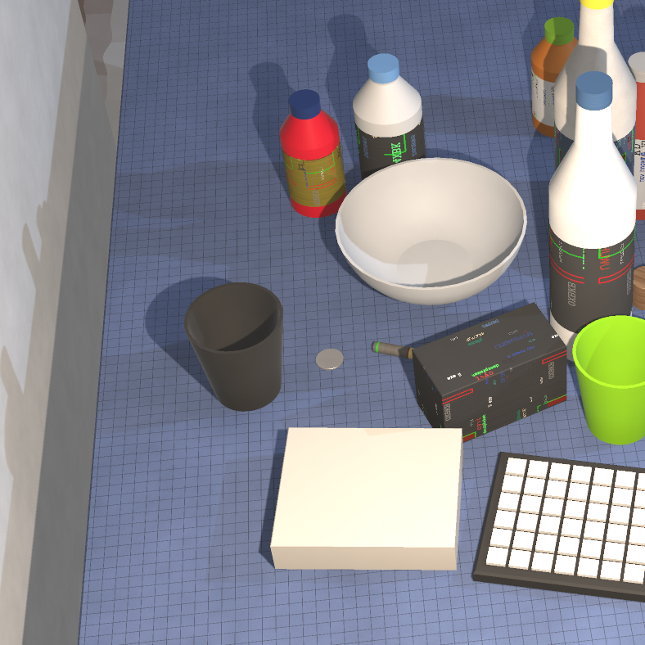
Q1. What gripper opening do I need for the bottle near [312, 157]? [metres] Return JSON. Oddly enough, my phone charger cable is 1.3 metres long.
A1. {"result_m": 0.06}

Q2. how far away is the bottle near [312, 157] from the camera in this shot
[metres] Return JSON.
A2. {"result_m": 1.62}

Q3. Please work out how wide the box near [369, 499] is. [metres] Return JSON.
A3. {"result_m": 0.15}

